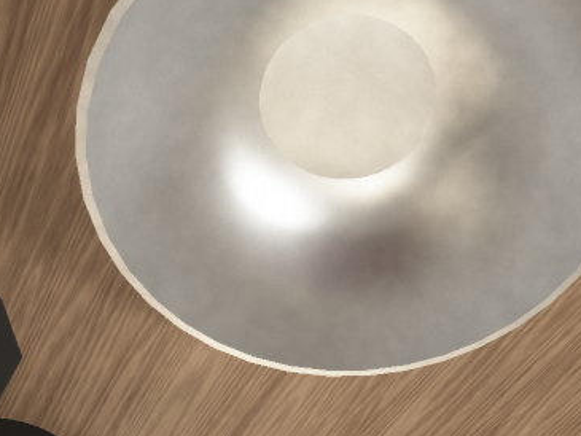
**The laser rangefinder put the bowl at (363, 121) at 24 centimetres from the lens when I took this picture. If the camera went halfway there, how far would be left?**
12 centimetres.

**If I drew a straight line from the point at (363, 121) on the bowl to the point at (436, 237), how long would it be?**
Approx. 5.8 centimetres.

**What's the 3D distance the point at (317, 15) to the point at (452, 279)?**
Approx. 11.7 centimetres.

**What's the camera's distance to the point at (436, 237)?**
Approx. 24.9 centimetres.

